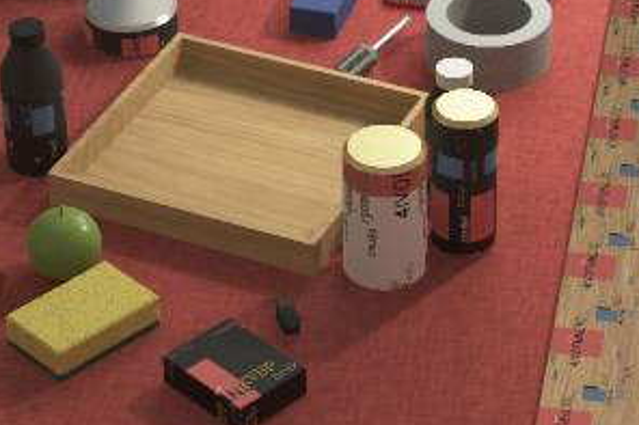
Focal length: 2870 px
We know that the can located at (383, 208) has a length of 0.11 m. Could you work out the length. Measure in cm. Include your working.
Physical size ≈ 11.0 cm (your figure)
No estimate is needed, so the answer is 11.0 cm.
